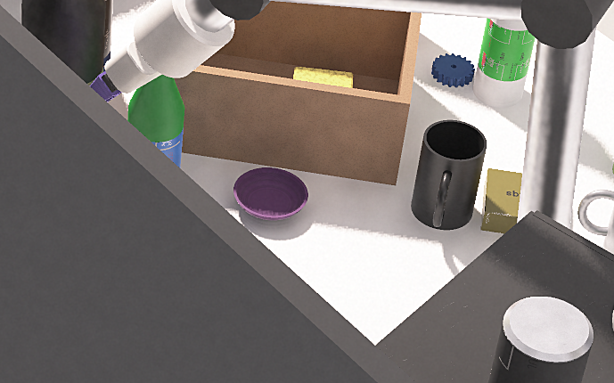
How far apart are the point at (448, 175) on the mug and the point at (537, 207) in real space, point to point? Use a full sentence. The segment joining the point at (448, 175) on the mug and the point at (537, 207) has a length of 0.37 m.
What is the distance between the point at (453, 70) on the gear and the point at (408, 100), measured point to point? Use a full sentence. A string stretched from the point at (453, 70) on the gear to the point at (408, 100) would measure 0.24 m.
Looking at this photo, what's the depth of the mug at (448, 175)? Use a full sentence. In camera coordinates, the mug at (448, 175) has a depth of 2.13 m.
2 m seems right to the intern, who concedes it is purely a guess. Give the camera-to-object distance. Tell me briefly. The mug at (448, 175) sits 2.13 m from the camera.
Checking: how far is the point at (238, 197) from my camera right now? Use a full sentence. In camera coordinates, the point at (238, 197) has a depth of 2.18 m.
